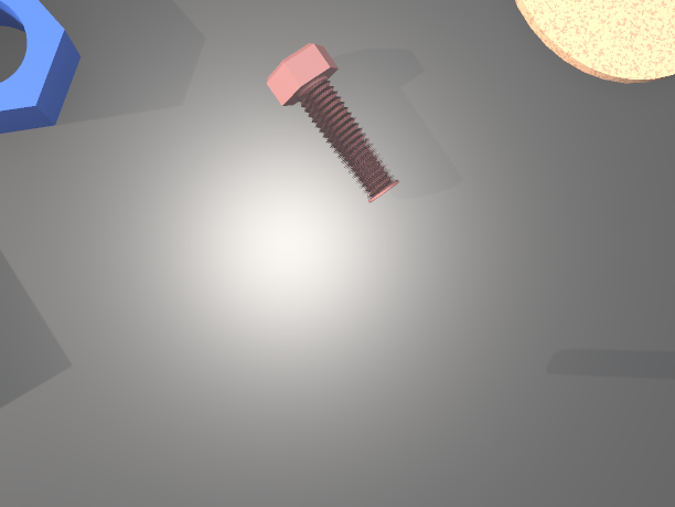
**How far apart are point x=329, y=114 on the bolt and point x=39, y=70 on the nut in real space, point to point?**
3.2 inches.

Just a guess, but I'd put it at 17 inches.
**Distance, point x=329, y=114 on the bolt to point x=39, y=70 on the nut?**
3.2 inches.

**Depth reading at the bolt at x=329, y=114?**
7.3 inches.

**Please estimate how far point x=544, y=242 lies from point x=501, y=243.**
0.6 inches.

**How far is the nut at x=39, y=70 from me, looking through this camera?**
6.5 inches.

